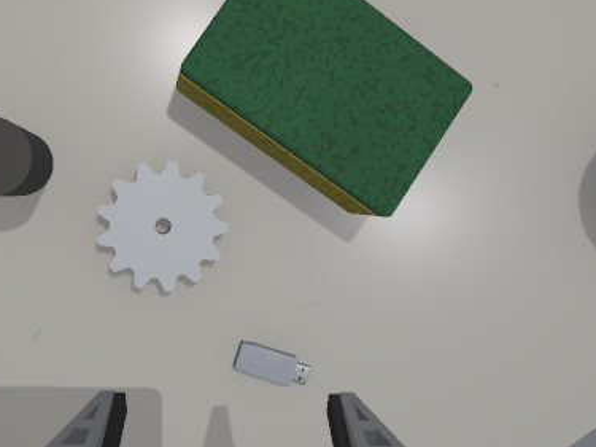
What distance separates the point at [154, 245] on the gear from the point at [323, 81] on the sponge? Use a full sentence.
Taking depth into account, the point at [154, 245] on the gear and the point at [323, 81] on the sponge are 0.088 m apart.
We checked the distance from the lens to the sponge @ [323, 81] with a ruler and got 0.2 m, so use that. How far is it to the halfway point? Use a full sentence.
That comes to 0.1 m.
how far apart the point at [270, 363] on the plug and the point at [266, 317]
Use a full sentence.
The distance from the point at [270, 363] on the plug to the point at [266, 317] is 0.019 m.
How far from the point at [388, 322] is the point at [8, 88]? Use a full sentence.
As the crow flies, the point at [8, 88] to the point at [388, 322] is 0.187 m.
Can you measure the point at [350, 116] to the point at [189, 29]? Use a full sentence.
From the point at [350, 116] to the point at [189, 29] it is 0.078 m.
